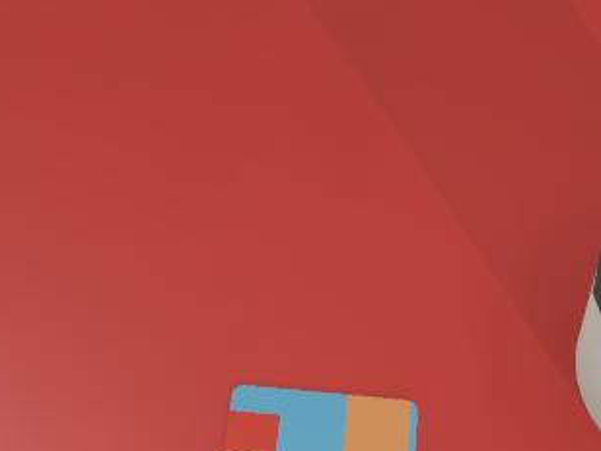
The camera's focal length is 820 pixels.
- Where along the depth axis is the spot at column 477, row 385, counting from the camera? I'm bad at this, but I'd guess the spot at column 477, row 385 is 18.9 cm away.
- roughly 24 cm
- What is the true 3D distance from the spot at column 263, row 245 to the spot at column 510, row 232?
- roughly 7.9 cm
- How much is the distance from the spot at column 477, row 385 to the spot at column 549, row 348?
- roughly 2.4 cm
